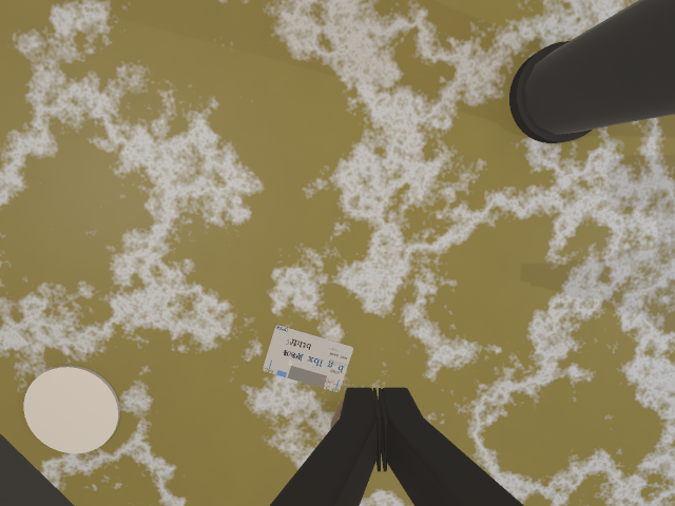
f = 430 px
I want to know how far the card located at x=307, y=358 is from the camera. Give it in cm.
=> 45.6 cm
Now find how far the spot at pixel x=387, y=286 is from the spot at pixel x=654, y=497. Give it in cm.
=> 39.6 cm
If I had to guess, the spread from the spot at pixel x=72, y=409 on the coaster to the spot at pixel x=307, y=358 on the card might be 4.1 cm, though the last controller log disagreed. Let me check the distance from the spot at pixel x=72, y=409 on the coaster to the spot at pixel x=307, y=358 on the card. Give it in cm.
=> 25.7 cm
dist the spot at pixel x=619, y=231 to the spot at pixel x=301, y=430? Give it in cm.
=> 39.5 cm
